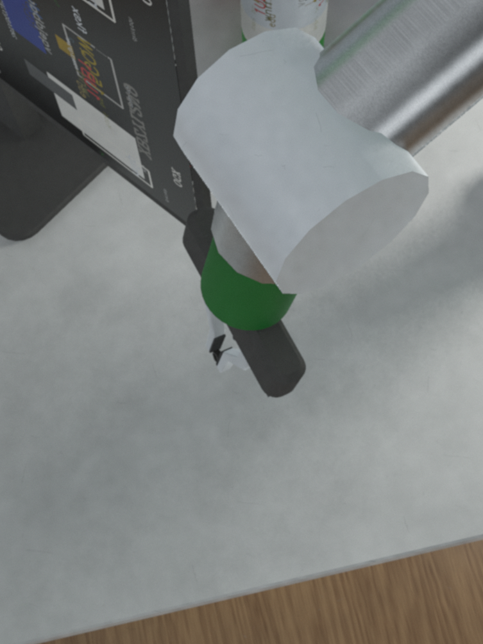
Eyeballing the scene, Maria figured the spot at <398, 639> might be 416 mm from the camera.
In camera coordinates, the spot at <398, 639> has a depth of 1514 mm.
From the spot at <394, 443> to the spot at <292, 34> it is 456 mm.
